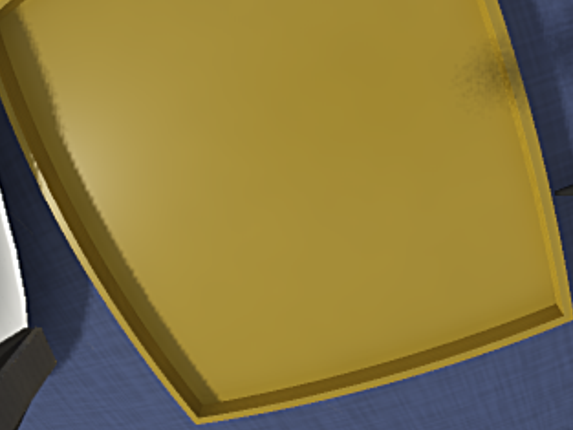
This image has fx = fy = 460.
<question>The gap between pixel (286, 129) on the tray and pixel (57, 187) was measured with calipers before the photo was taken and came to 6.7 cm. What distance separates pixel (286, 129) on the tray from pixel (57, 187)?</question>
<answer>6.7 cm.</answer>
